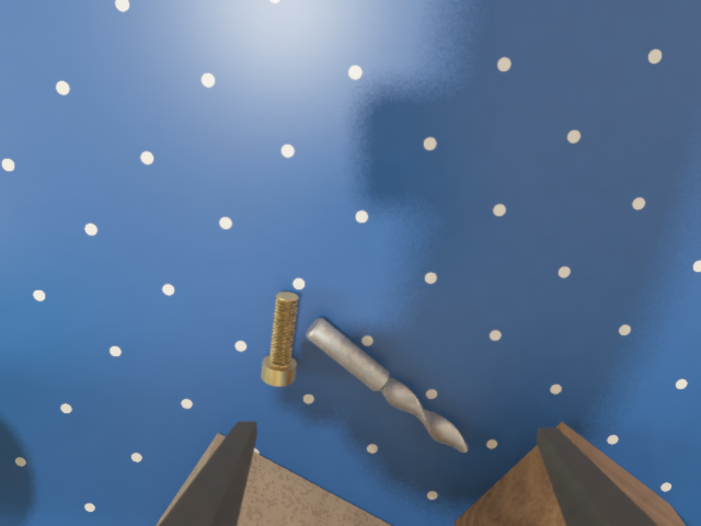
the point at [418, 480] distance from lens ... 231 millimeters.
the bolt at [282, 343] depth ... 202 millimeters.
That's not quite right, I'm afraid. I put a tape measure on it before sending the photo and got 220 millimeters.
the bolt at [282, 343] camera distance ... 220 millimeters.
